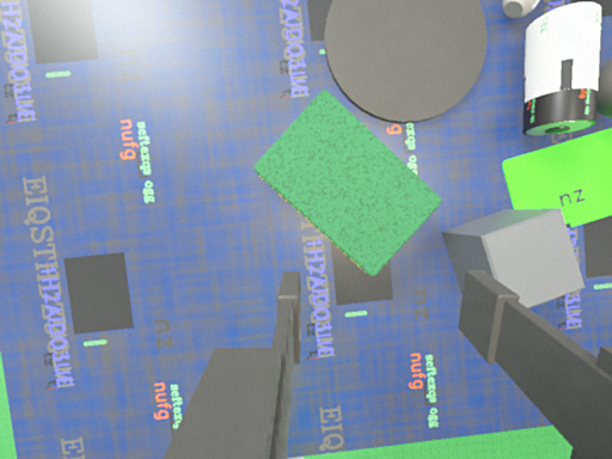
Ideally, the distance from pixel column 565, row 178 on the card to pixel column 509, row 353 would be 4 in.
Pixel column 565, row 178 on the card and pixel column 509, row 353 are 6 in apart.
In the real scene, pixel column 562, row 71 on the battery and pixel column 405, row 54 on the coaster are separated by 3 in, point to point.
